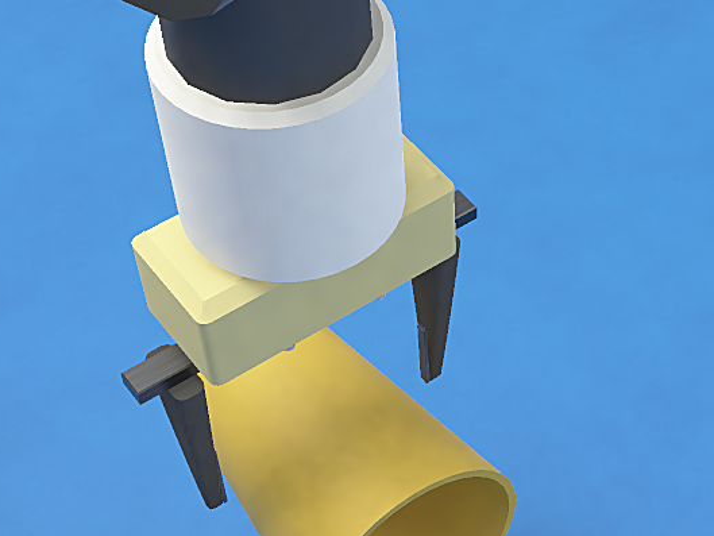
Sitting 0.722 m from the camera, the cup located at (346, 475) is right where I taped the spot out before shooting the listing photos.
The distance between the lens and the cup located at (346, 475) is 0.722 m.
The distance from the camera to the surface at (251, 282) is 0.638 m.
